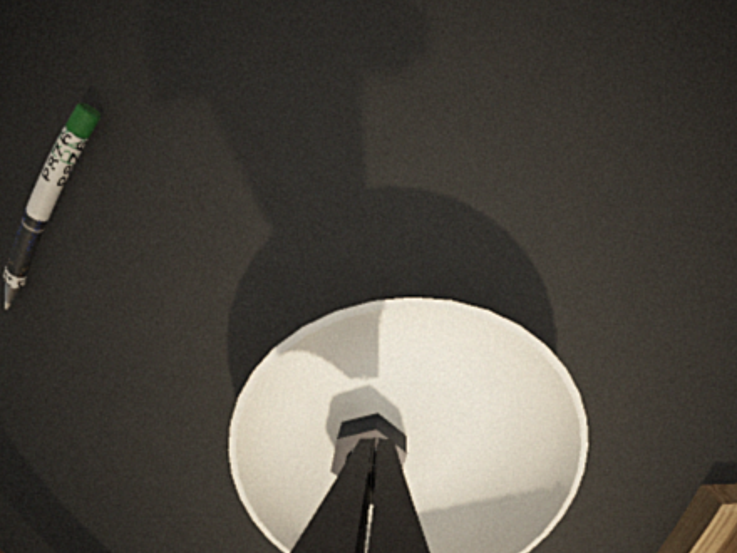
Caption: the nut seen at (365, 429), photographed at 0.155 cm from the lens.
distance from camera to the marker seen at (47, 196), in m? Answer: Around 0.162 m.
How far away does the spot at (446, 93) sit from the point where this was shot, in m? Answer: Around 0.155 m.
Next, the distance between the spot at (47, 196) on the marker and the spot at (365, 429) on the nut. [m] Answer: Around 0.219 m.
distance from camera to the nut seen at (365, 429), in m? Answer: It looks closer to 0.155 m, so I'd double-check that 0.155 cm.
